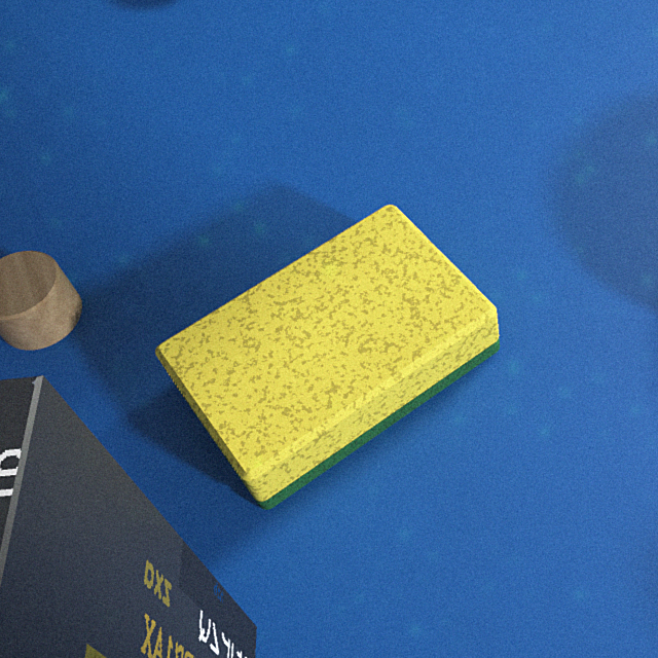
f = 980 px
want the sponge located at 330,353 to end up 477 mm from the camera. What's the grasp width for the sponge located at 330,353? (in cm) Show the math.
Depth: about 34.6 cm
Edge pixels: (282, 269), (390, 425)
Size in the image = sqrt((390 - 282)^2 + (425 - 269)^2) = 190 px
Real size = depth * size in the image / focal length = 34.6 * 190 / 980 = 6.7 cm
